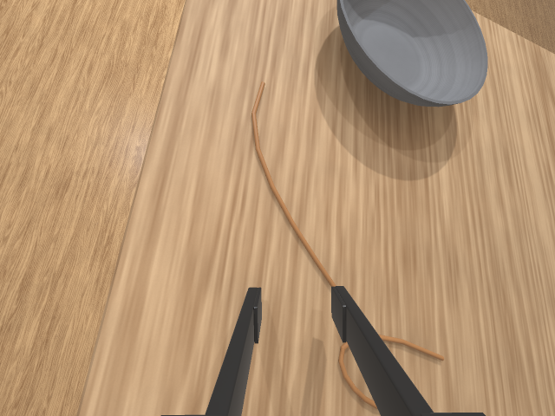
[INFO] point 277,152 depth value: 7.4 inches
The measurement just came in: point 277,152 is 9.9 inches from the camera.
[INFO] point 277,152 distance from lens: 9.9 inches
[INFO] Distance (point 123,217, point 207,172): 39.3 inches
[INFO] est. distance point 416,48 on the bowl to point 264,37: 10.1 inches
